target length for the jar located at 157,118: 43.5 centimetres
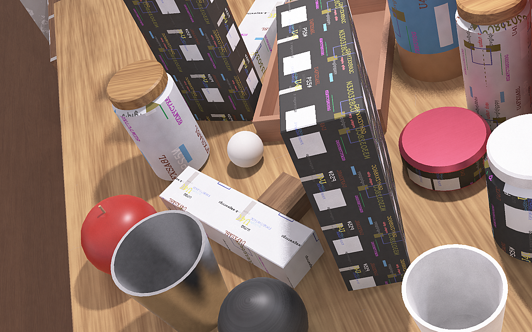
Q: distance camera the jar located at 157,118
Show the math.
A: Real span ~ 12.7 cm
Edge pixels: (127, 65), (184, 169)
Span in the image = sqrt((184 - 127)**2 + (169 - 65)**2) = 119 px
Focal length ~ 650 px
Distance from the camera = focal length * real span / span in the image = 650 * 12.7 / 119 = 69.4 cm
